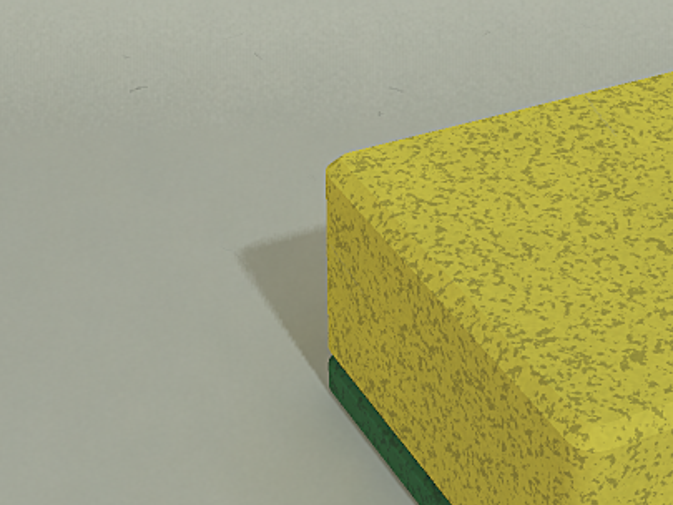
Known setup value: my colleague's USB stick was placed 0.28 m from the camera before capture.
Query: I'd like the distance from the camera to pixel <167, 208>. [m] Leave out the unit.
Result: 0.326
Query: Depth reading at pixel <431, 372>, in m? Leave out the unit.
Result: 0.247
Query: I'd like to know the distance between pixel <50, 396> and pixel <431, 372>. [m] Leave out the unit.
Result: 0.065
